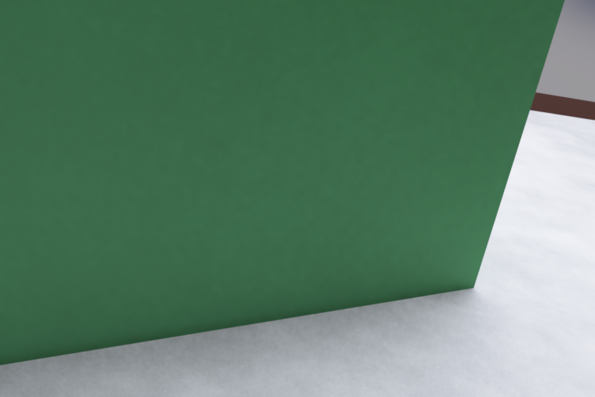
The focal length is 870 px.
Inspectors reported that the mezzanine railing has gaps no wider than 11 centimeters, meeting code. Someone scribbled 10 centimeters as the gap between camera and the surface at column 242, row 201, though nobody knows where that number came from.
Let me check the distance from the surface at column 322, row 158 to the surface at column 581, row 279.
23.7 centimeters.
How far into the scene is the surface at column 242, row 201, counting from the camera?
36.3 centimeters.
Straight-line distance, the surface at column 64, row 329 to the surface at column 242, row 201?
8.7 centimeters.
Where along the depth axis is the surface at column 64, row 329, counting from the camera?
33.6 centimeters.
